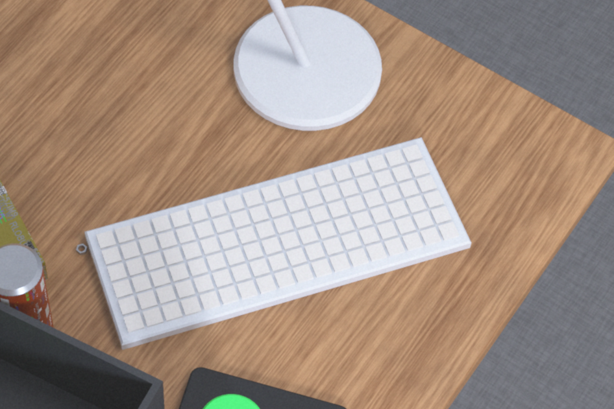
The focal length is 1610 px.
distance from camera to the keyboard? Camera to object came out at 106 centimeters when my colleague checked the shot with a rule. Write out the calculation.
Distance ≈ 106.0 cm (from the question)
There's nothing to calculate: the depth is 106.0 cm.
